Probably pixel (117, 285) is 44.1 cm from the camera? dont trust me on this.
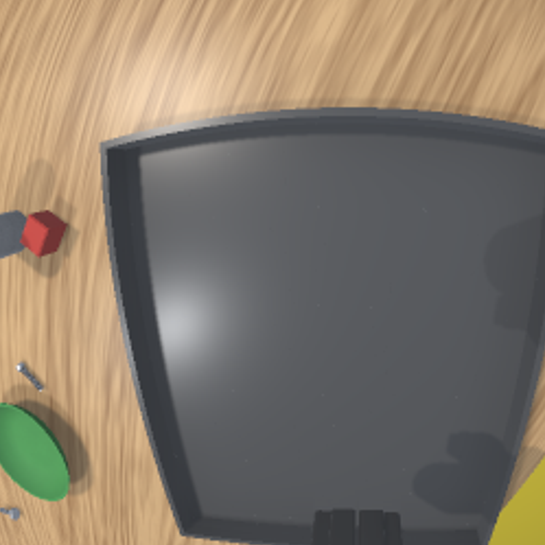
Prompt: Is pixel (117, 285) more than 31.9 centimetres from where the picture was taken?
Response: No

